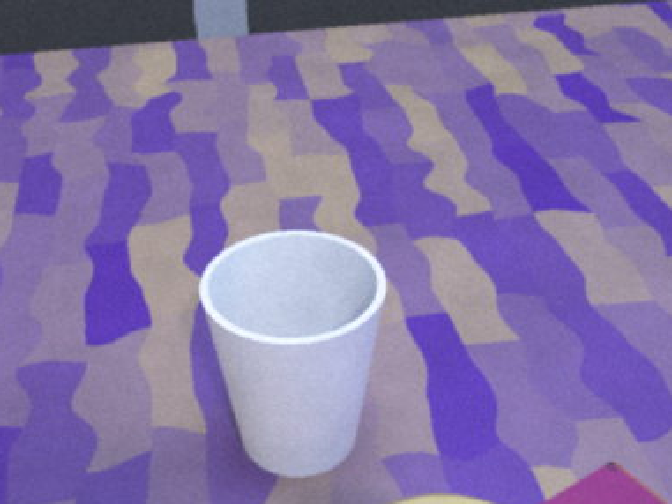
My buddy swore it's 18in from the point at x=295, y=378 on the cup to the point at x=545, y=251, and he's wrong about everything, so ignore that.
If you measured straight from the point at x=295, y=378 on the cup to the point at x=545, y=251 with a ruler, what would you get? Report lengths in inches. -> 9.8in
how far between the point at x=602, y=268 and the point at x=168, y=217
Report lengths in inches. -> 10.9in
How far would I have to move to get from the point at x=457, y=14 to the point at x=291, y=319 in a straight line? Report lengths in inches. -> 99.3in
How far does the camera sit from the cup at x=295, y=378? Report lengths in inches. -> 14.3in
